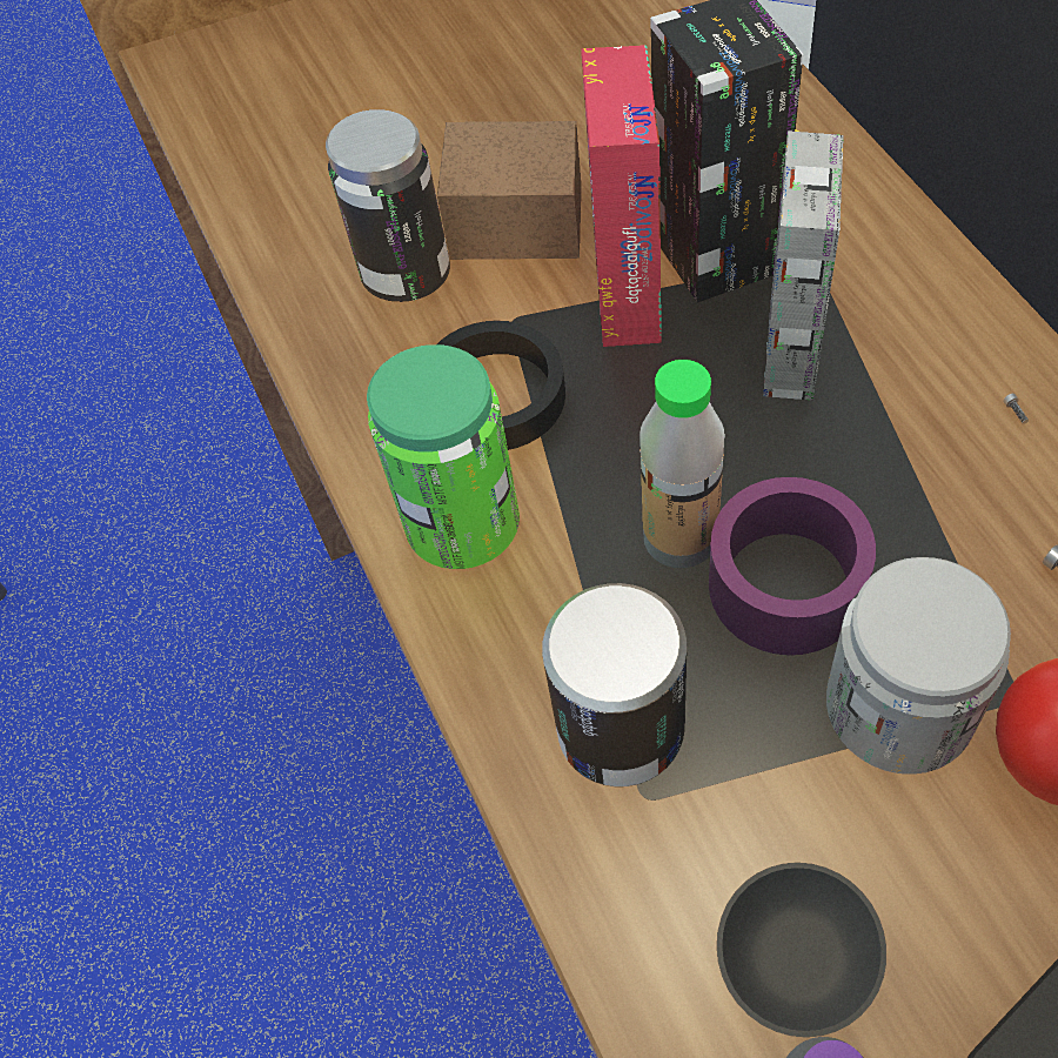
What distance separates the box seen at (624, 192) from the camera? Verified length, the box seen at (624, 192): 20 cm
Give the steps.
Actual span = 20.0 cm, as given
Endpoints: (616, 47), (637, 344)
Span in the image = √((637 − 616)² + (344 − 47)²) = 298 px
Focal length ≈ 1220 px
Distance from the camera = focal length × actual span / span in the image = 1220 × 20.0 / 298 = 81.9 cm
